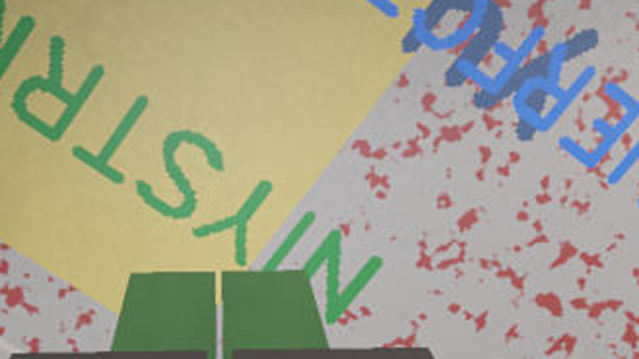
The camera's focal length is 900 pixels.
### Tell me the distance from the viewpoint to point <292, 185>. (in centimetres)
22.7 cm

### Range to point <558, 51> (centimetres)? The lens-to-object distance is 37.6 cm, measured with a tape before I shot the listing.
37.6 cm

